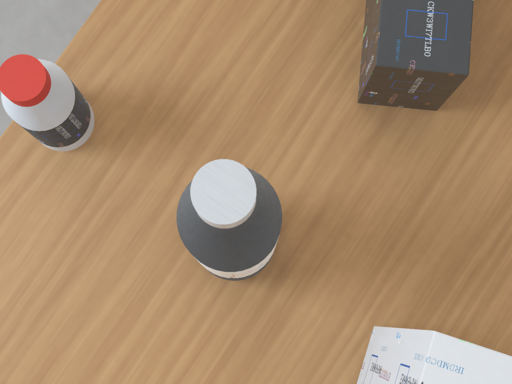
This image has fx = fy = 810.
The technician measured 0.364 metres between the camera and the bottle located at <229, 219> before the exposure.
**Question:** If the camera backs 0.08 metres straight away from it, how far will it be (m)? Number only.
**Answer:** 0.444

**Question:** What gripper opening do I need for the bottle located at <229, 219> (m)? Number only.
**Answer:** 0.06

